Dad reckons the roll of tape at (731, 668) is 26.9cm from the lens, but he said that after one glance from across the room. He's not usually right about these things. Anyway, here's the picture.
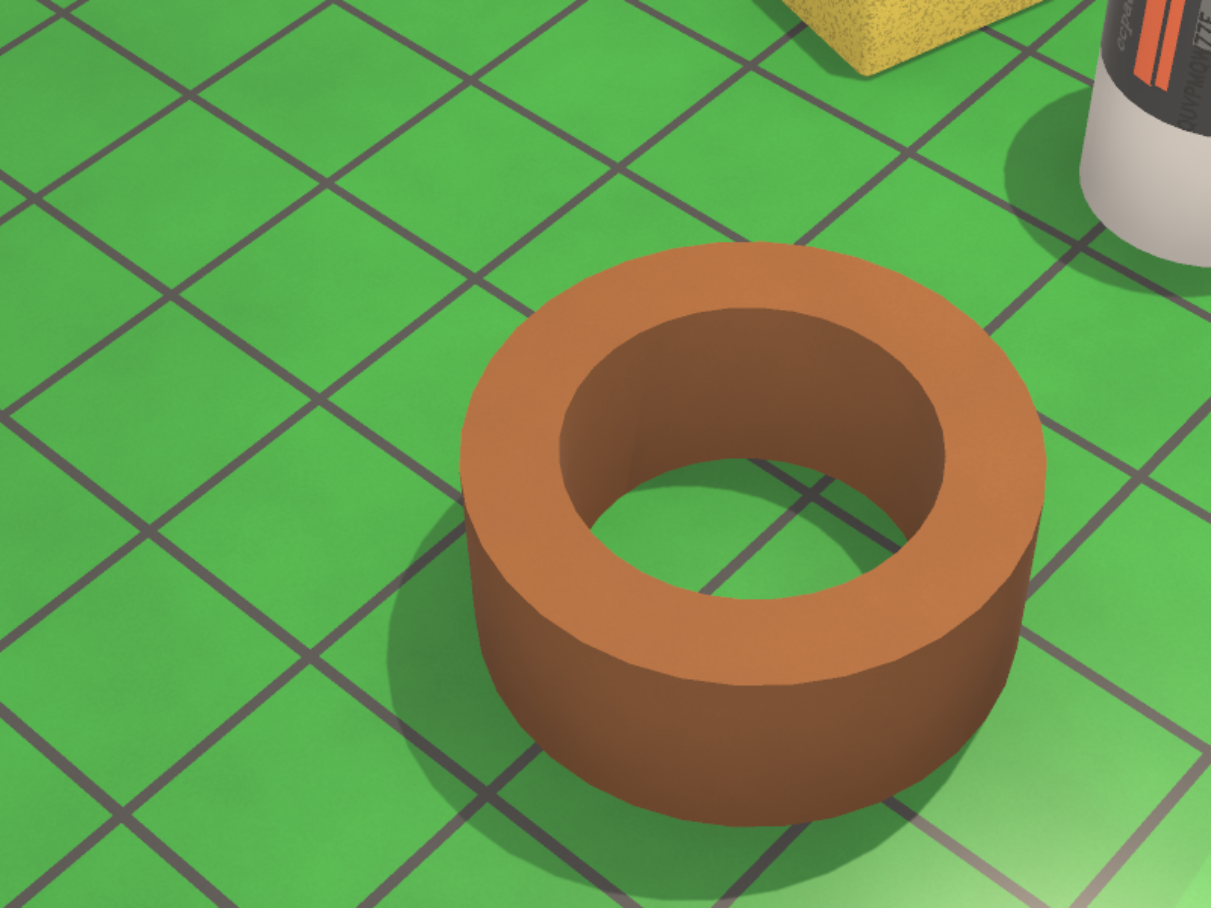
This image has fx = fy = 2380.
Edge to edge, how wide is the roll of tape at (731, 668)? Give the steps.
Depth ≈ 45.6 cm
Edge pixels: (466, 534), (1037, 534)
Span in the image = 1037 - 466 = 571 px
True span = depth * span in the image / focal length = 45.6 * 571 / 2380 = 10.9 cm
